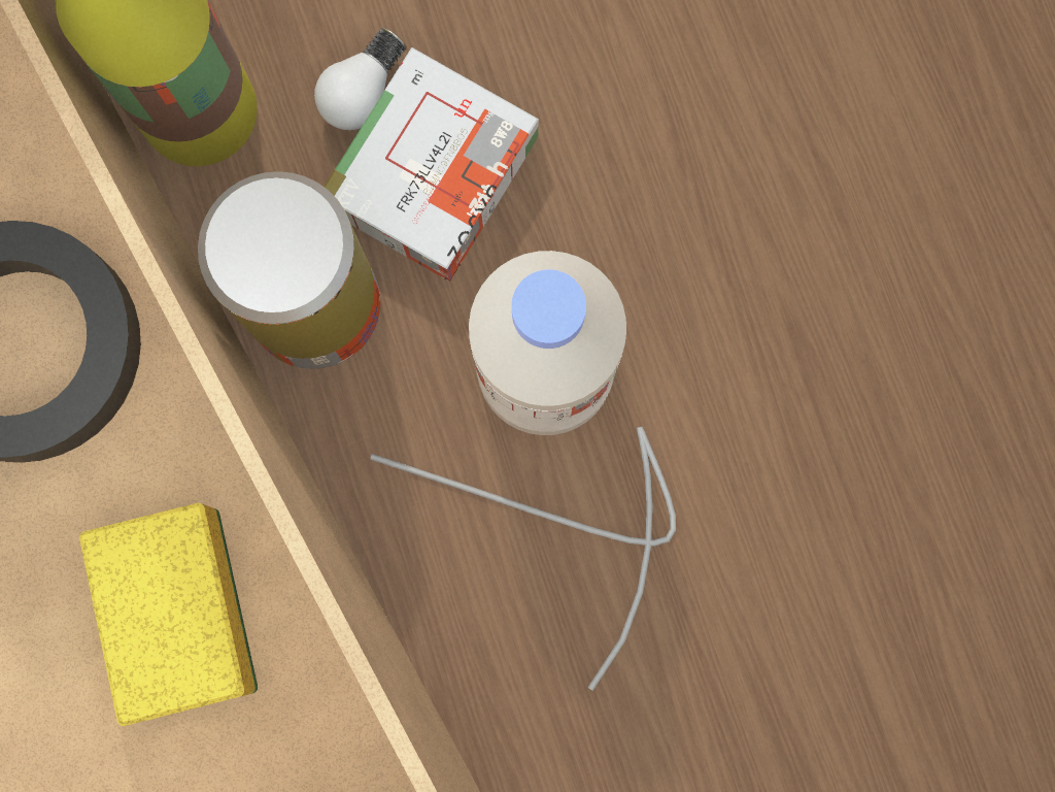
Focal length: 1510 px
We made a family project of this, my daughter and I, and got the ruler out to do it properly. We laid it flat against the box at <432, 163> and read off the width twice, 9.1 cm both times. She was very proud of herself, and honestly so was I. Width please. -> 9.1 cm
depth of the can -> roughly 75.8 cm
